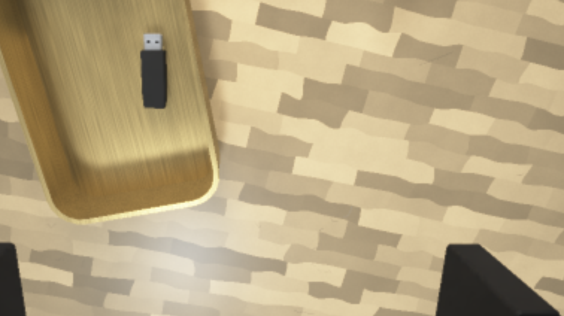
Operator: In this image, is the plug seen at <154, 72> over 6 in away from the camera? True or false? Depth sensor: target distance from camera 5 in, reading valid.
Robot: False
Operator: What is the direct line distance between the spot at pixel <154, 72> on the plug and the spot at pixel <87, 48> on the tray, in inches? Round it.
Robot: Around 1 in
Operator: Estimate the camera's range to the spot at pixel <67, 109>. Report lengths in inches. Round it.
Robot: Around 5 in
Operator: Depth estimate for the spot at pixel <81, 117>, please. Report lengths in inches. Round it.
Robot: Around 5 in
